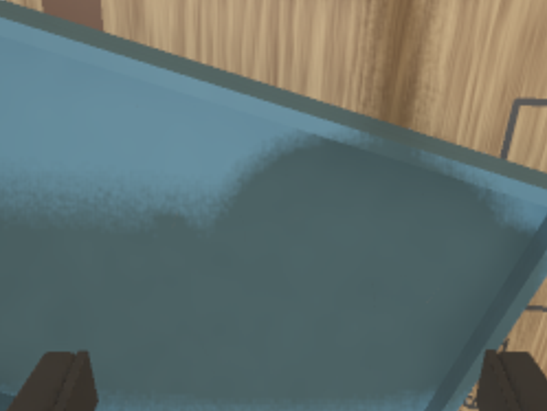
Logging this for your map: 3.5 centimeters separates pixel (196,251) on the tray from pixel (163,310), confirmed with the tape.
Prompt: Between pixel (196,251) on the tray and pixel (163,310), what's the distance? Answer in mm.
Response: 35 mm

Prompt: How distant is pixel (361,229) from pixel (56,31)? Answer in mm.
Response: 128 mm

